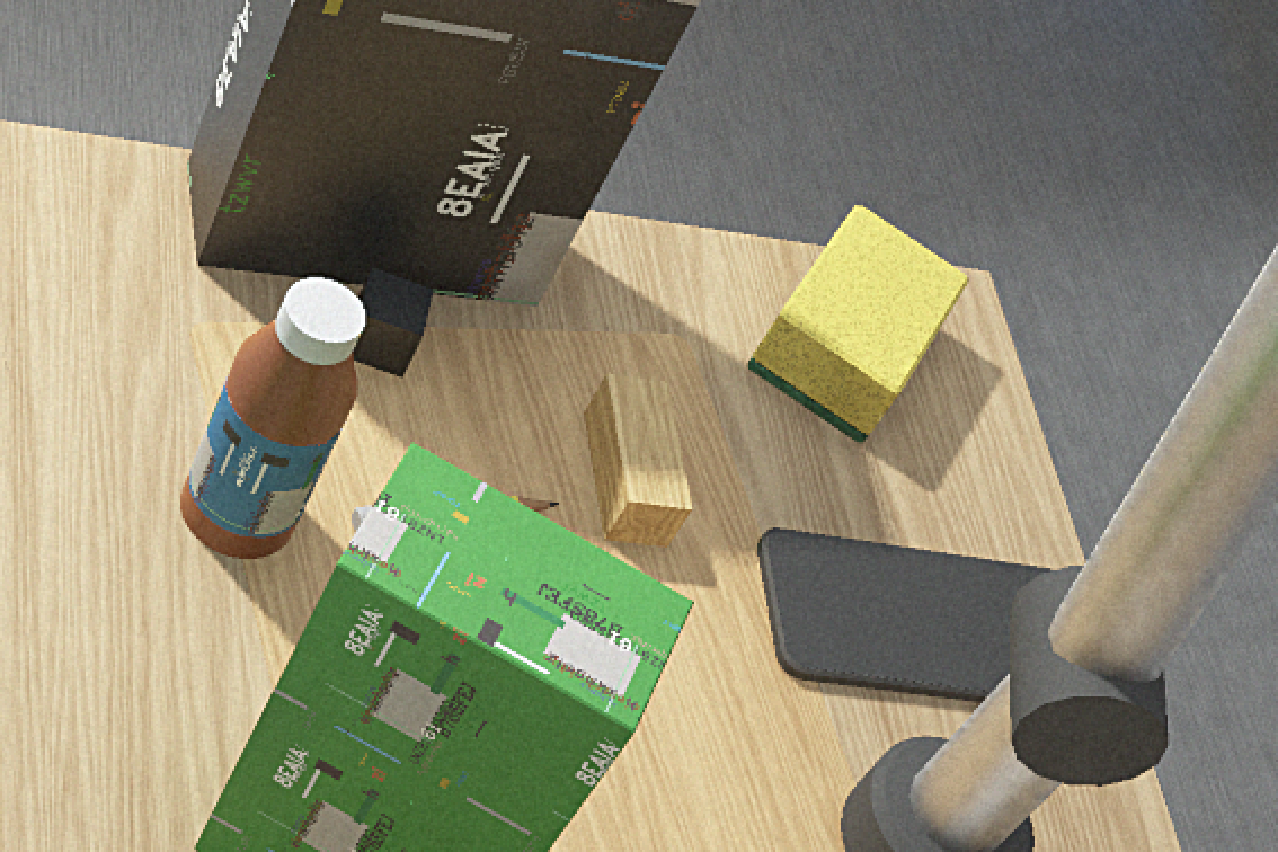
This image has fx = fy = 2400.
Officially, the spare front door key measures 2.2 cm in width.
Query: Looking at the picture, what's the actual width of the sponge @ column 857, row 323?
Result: Around 6.4 cm.
